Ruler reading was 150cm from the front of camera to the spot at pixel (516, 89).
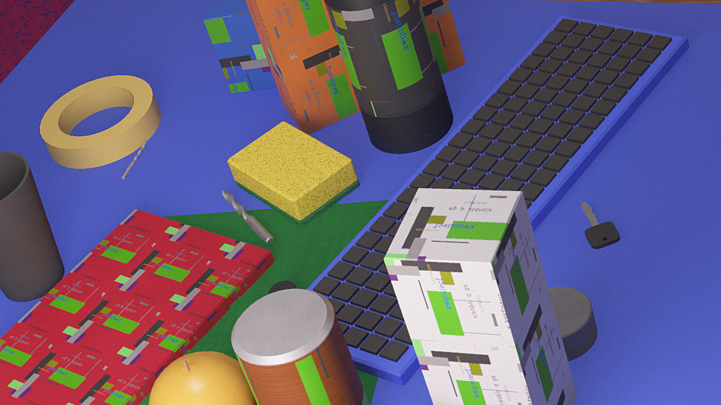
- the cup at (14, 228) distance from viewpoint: 142cm.
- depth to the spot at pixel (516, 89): 150cm.
